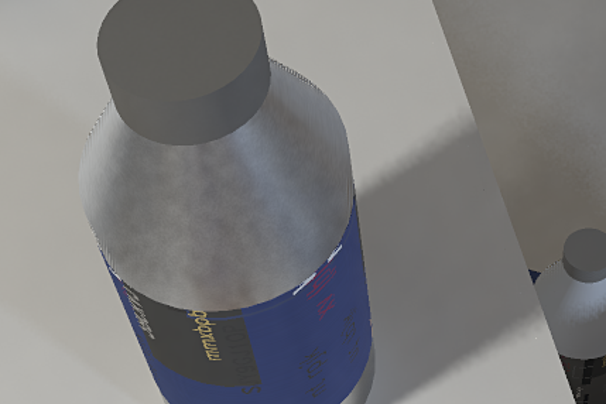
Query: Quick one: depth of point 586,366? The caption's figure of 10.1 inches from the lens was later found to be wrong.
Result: 34.9 inches.
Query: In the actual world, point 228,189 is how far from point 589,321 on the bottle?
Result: 24.5 inches.
